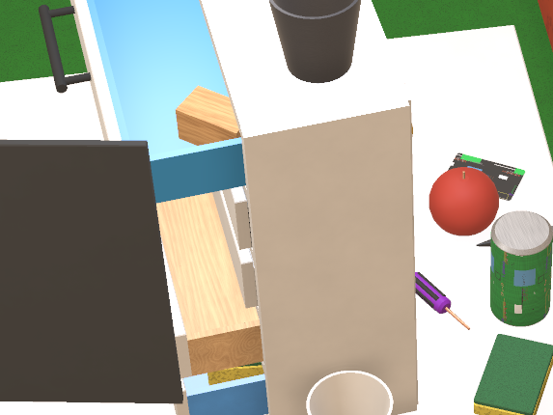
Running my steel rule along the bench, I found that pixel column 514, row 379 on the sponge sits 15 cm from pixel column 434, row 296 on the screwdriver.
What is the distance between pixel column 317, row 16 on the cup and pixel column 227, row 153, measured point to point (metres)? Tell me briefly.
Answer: 0.16 m
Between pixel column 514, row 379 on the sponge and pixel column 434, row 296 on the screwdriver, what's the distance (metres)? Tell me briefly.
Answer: The answer is 0.15 m.
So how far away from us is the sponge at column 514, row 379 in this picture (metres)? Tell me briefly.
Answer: It's 2.3 m away.
